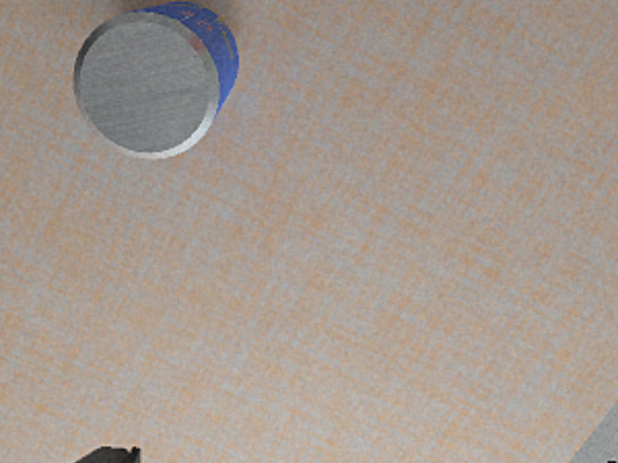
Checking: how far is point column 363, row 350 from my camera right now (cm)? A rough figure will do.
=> 51 centimetres
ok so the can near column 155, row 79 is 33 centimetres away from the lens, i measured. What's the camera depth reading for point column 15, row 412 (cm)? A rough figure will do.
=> 53 centimetres
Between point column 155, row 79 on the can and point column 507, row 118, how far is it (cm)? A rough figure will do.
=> 23 centimetres
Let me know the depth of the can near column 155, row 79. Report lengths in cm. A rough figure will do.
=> 33 centimetres
